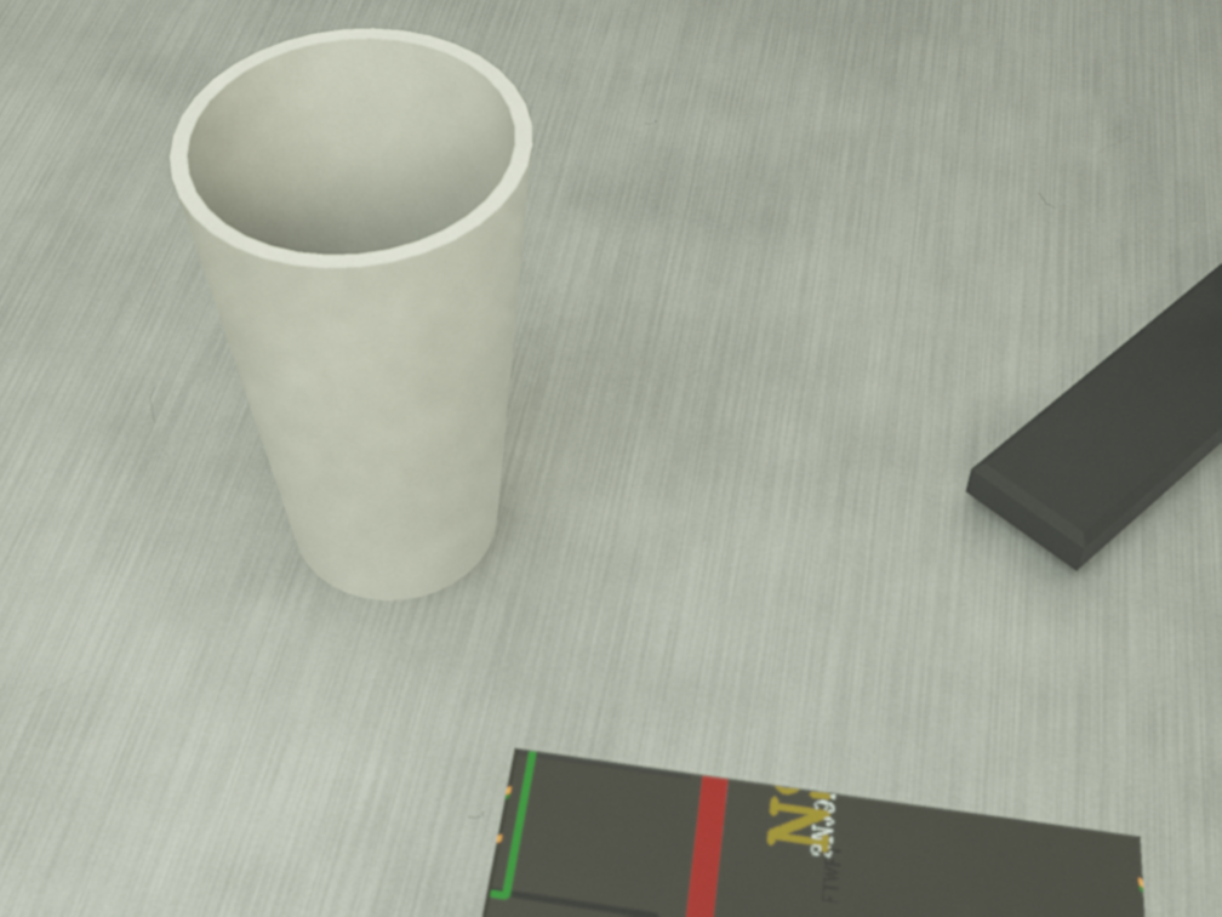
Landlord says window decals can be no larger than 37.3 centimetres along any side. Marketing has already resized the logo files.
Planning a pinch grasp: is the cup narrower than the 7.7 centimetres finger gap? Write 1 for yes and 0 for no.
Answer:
1
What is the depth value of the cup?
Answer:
33.2 centimetres
